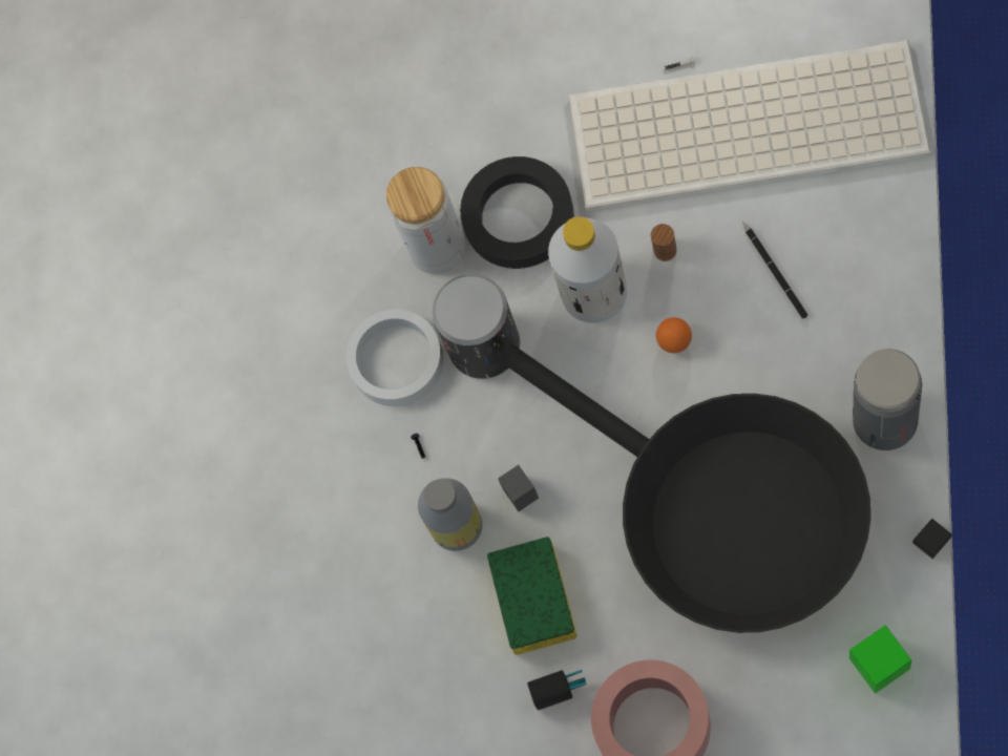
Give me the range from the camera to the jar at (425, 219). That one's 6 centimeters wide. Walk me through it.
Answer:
Physical size = 6.0 cm (given)
Endpoints: (398, 232), (453, 207)
Apparent size = √((453 - 398)² + (232 - 207)²) = 60 px
Focal length ≈ 2400 px
Depth = focal length × physical size / apparent size = 2400 × 6.0 / 60 = 240.0 cm
